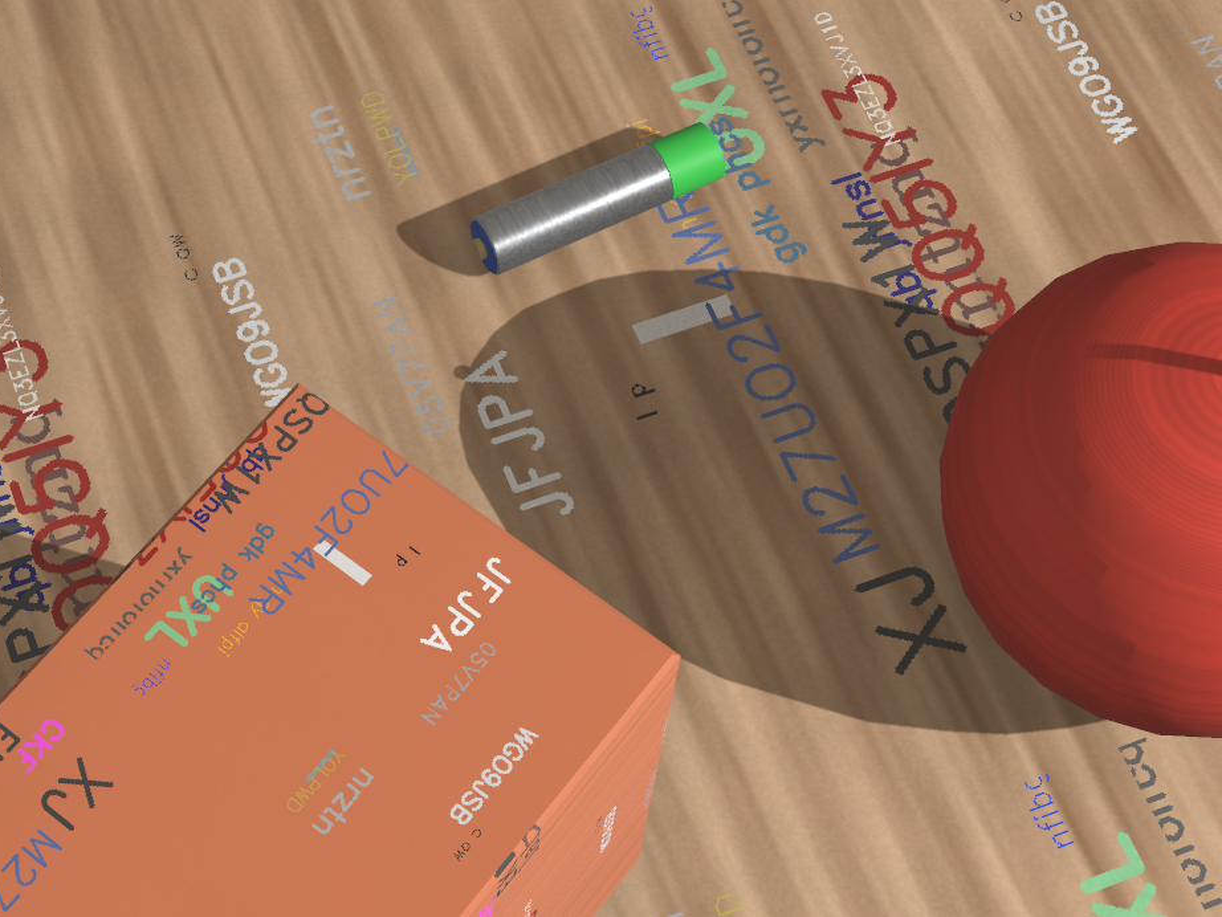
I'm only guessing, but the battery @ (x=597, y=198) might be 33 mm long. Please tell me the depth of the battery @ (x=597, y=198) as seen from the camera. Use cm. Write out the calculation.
Actual span ~ 4.6 cm
Opposite edges: (475, 250), (720, 145)
Apparent span = sqrt((720 - 475)**2 + (250 - 145)**2) = 267 px
Focal length ~ 2700 px
Distance = focal length * actual span / apparent span = 2700 * 4.6 / 267 = 46.5 cm
